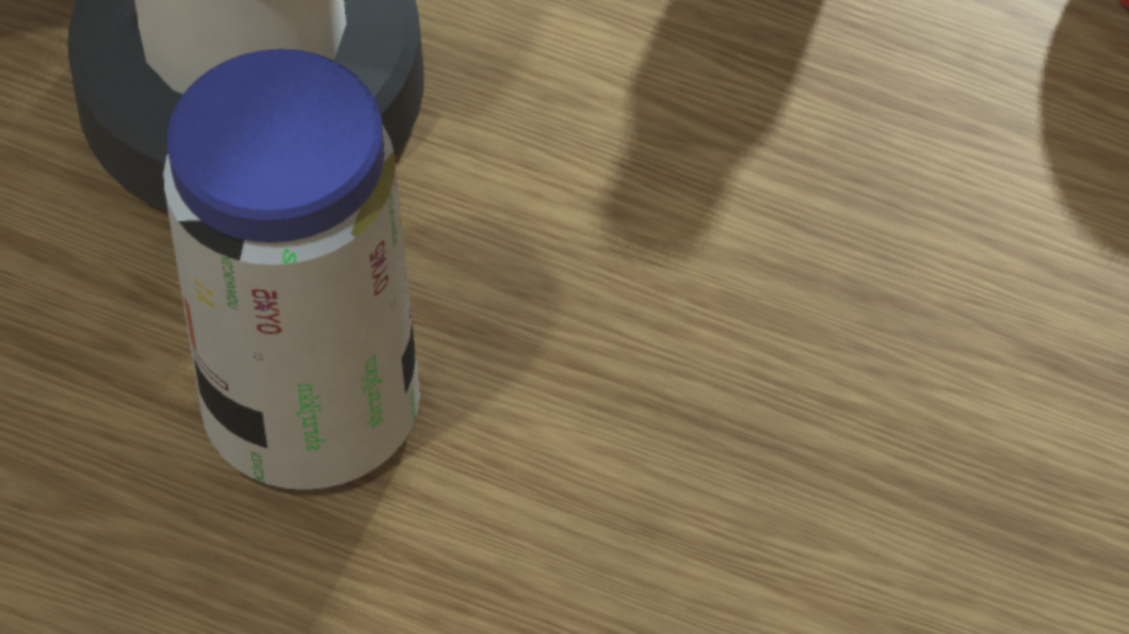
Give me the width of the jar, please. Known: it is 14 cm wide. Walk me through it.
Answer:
True size = 14.0 cm (your figure)
There's nothing to calculate: the width is 14.0 cm.
